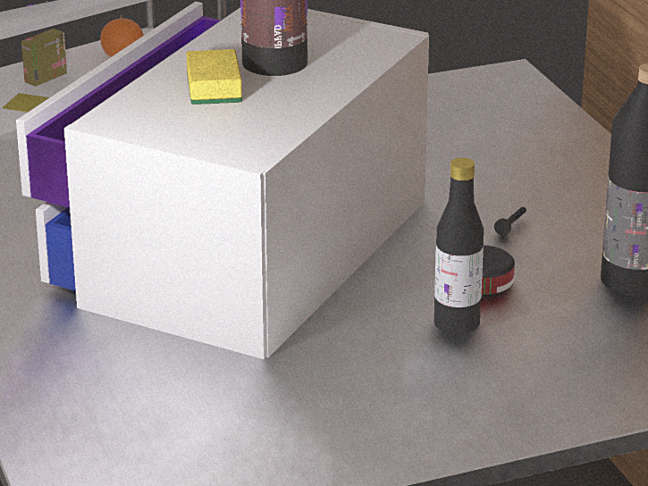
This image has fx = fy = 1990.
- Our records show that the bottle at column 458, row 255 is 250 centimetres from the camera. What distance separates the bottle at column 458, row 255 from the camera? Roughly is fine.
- 250 centimetres
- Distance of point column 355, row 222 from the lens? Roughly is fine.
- 266 centimetres
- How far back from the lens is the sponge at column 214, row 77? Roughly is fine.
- 255 centimetres
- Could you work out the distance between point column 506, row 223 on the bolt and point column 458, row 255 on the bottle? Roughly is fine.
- 29 centimetres
